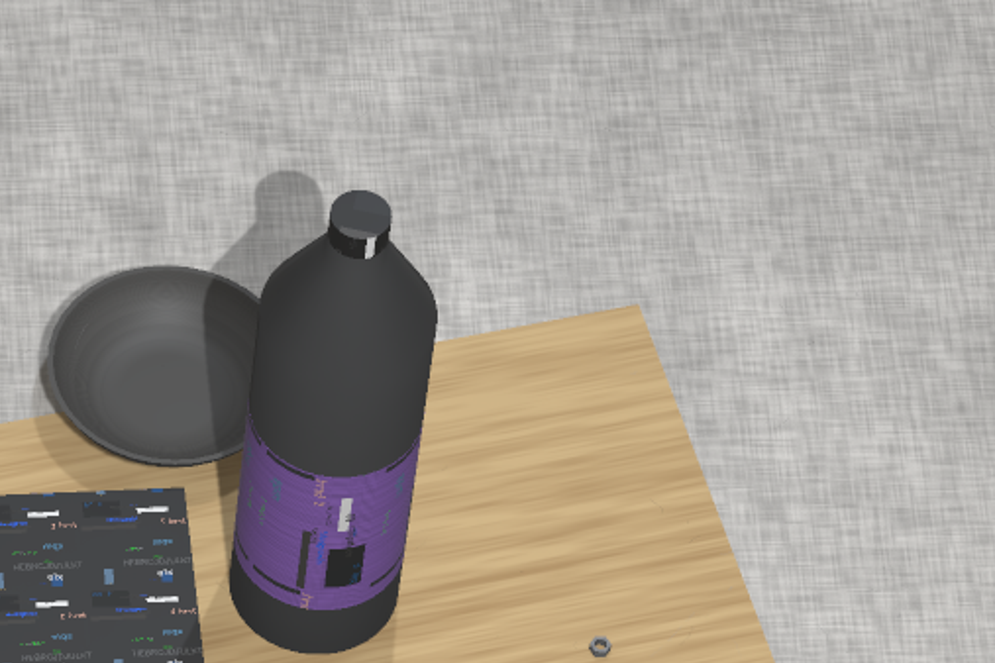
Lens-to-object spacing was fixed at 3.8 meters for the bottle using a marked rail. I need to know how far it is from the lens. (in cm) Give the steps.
Distance from the camera = 380.0 cm (from the question)
No estimate is needed, so the answer is 380.0 cm.
